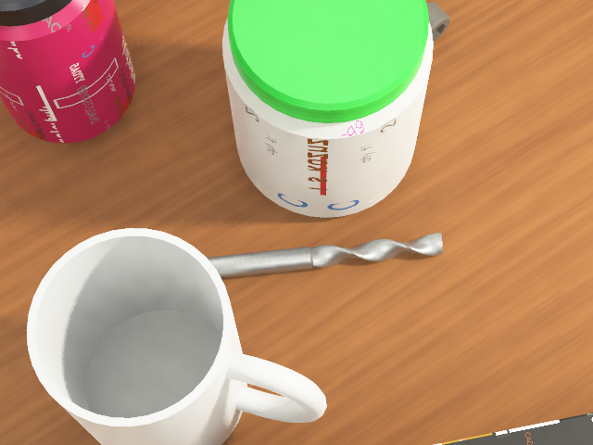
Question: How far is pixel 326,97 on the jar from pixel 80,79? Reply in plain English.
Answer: 12.1cm

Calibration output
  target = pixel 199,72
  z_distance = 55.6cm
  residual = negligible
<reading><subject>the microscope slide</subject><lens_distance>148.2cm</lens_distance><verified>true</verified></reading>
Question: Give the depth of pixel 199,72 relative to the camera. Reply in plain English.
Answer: No need to estimate: it's 55.6cm.

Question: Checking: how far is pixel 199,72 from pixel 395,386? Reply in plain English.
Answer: Straight line: 17.8cm.

